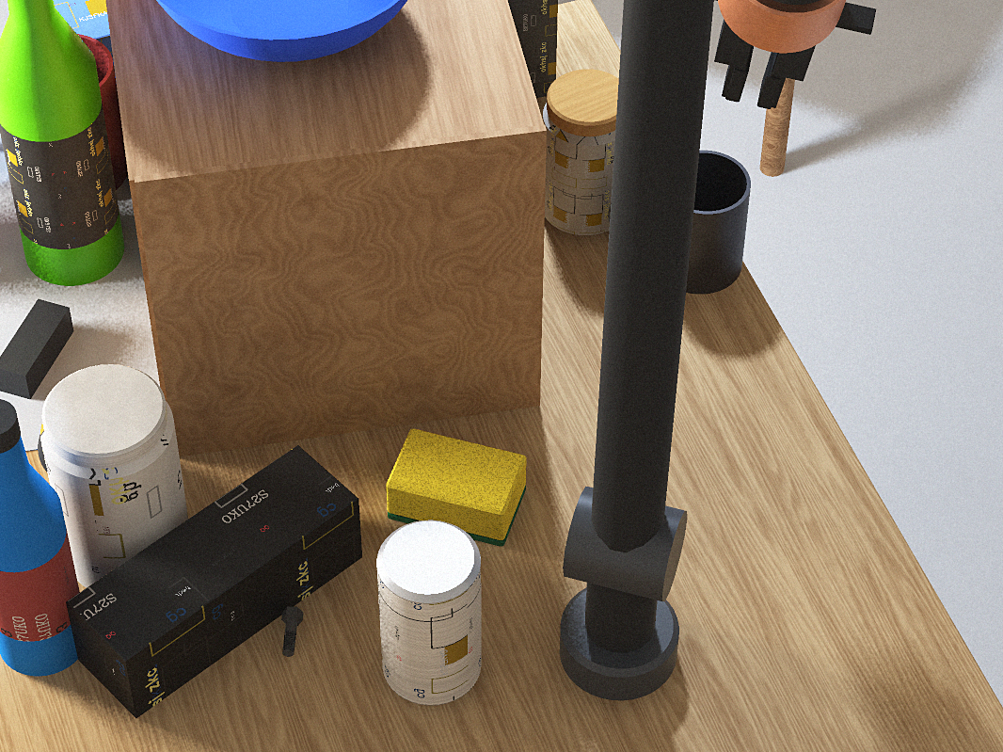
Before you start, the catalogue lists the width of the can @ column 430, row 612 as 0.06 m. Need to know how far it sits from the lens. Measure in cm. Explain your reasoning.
Actual span ≈ 6.0 cm (your figure)
Edges: (379, 613), (479, 612)
Apparent span = sqrt((479 - 379)^2 + (613 - 612)^2) = 100 px
Focal length ≈ 2480 px
Depth = focal length * actual span / apparent span = 2480 * 6.0 / 100 = 148.8 cm
